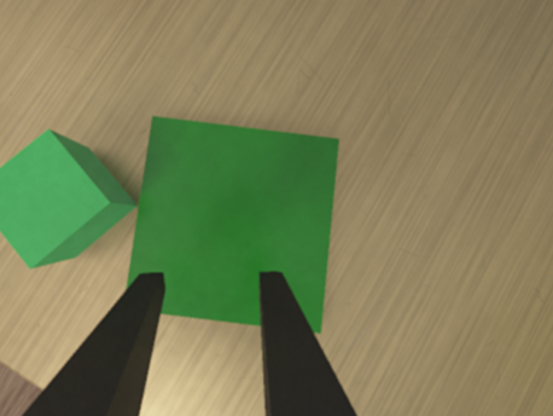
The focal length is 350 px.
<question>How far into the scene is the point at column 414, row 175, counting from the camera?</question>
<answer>about 144 mm</answer>
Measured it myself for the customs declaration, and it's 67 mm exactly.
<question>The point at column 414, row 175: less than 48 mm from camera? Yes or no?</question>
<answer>no</answer>
